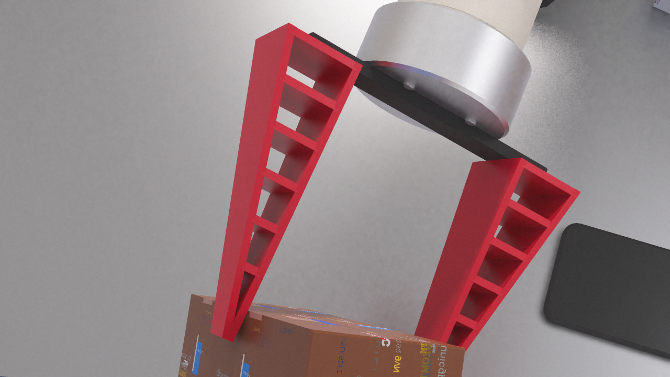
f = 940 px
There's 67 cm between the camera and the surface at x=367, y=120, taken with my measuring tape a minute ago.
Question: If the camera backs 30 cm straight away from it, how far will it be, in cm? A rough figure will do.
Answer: 97 cm

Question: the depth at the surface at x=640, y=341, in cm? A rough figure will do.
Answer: 61 cm

